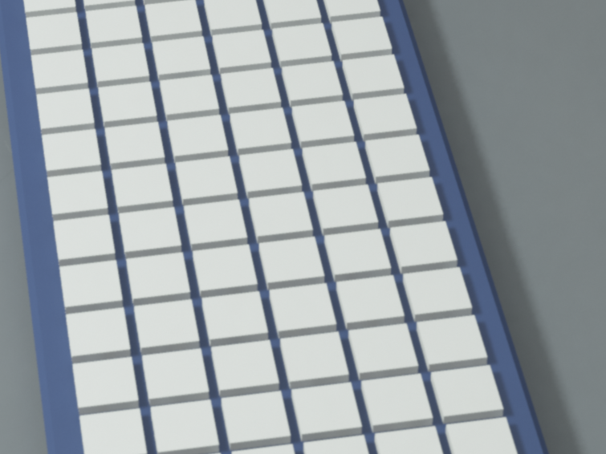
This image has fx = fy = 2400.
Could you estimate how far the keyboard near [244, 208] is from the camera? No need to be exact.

About 70cm from the camera.

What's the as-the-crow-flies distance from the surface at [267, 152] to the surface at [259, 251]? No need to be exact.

roughly 4cm

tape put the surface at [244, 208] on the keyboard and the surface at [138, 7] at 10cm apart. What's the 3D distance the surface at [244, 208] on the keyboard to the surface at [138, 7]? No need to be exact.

You said it's 10cm.

